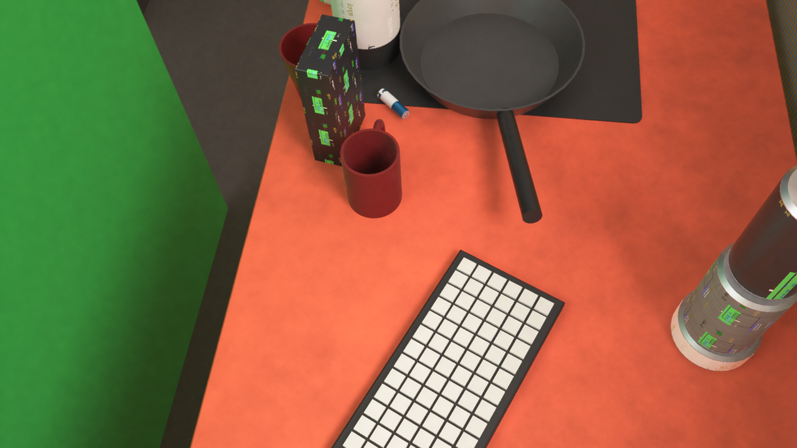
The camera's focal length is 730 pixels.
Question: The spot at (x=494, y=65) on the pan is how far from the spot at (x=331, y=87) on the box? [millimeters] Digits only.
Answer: 287

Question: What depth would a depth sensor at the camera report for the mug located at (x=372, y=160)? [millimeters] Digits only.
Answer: 876

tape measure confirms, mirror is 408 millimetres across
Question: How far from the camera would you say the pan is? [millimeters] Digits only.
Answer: 981

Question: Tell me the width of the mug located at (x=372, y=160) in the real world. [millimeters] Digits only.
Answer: 64

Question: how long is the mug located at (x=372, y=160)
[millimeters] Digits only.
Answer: 105

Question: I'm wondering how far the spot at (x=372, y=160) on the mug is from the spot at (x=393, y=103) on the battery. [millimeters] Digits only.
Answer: 104

